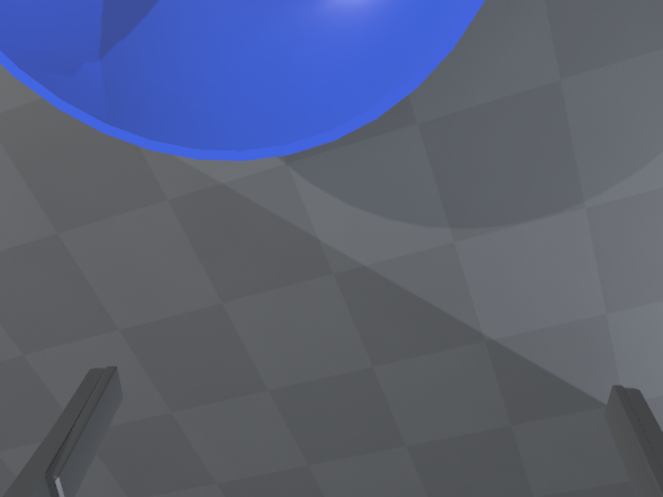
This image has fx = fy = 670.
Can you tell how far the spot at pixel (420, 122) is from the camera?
21.9 cm
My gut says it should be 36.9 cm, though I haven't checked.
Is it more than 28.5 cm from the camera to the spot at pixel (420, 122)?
No
